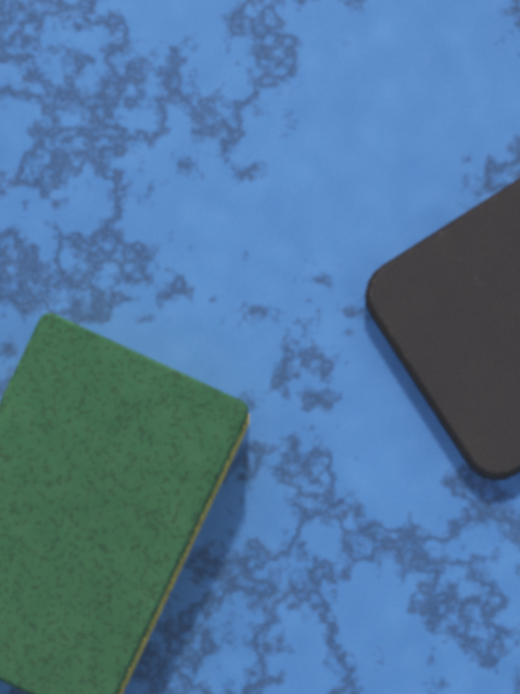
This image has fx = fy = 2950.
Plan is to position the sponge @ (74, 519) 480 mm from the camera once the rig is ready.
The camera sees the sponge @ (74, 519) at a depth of 896 mm.
